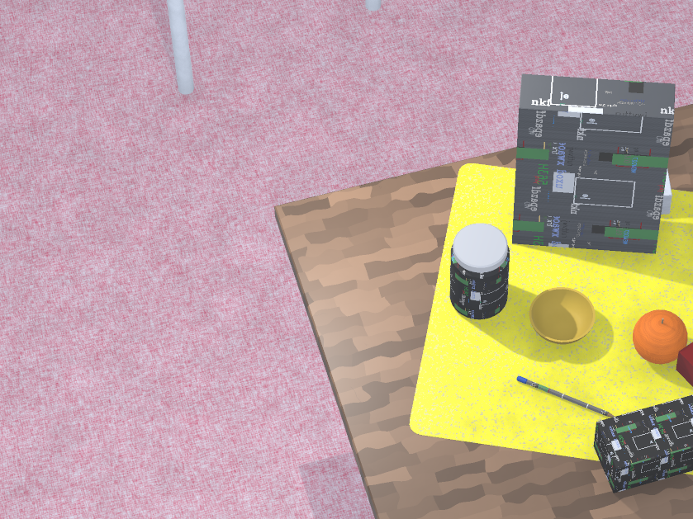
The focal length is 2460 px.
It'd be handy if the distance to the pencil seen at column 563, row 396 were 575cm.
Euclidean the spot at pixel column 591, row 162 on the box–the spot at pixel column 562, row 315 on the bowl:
22cm
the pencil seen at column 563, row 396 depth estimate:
318cm
